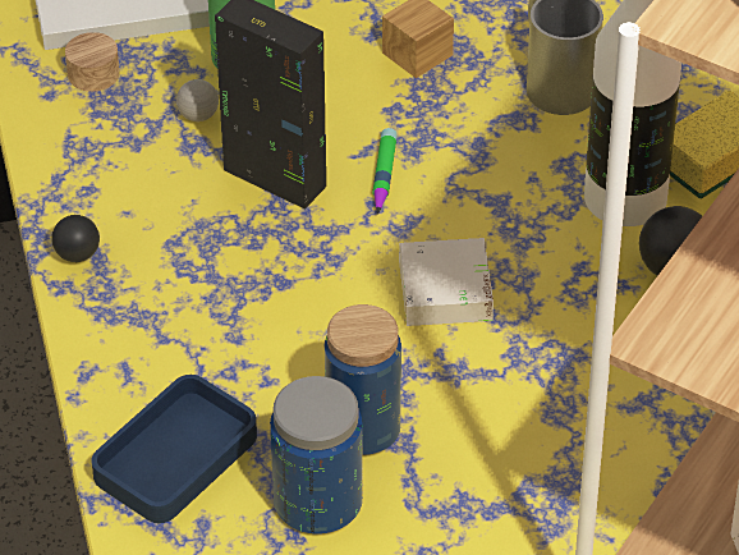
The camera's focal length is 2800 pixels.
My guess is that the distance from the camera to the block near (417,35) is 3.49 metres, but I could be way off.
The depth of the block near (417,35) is 2.64 metres.
